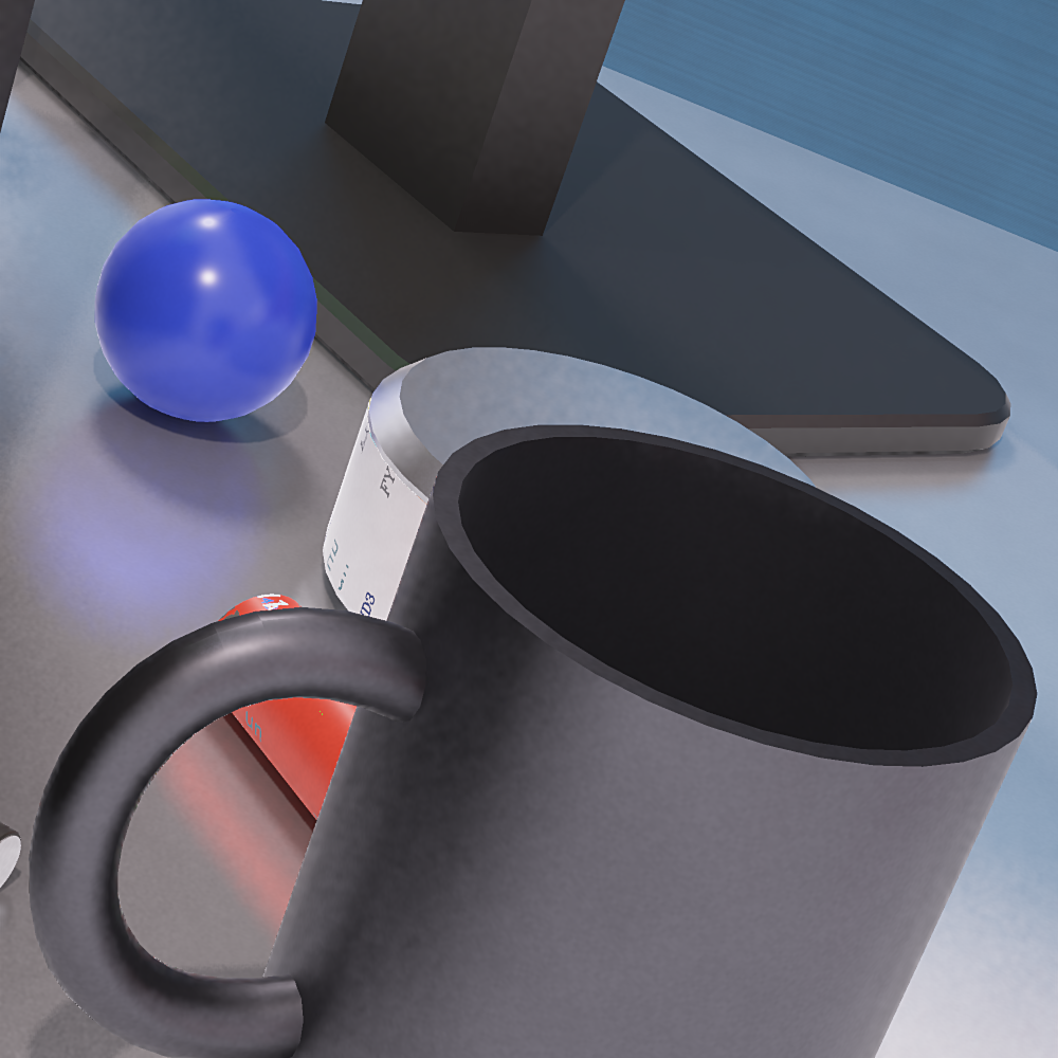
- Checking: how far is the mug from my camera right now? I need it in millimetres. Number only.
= 308
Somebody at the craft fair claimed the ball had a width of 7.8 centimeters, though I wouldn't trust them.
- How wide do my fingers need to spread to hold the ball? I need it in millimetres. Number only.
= 39
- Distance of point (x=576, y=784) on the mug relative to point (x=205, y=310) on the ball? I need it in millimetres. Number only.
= 217
